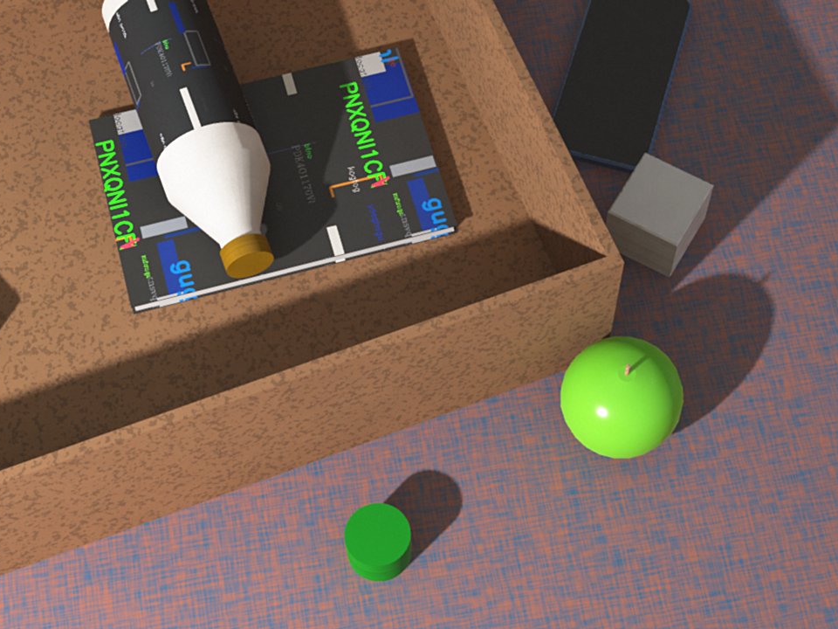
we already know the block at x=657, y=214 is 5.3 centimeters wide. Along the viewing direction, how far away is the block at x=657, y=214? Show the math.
Actual span = 5.3 cm (as stated)
Opposite edges: (618, 195), (695, 233)
Apparent span = sqrt((695 - 618)**2 + (233 - 195)**2) = 86 px
Focal length ~ 1630 px
Depth = focal length * actual span / apparent span = 1630 * 5.3 / 86 = 100.5 cm
